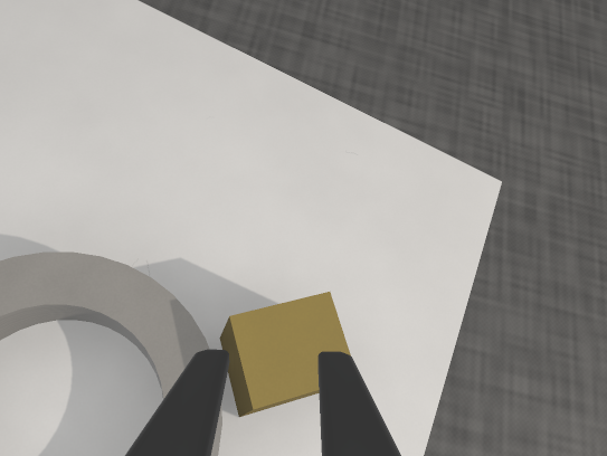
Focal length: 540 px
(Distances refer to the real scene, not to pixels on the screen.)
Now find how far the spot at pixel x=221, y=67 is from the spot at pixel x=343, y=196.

About 89 mm.

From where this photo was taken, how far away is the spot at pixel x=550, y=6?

Roughly 345 mm.

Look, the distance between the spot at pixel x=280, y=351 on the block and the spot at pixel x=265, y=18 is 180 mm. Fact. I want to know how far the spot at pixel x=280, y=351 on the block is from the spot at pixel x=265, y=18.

I get 180 mm.

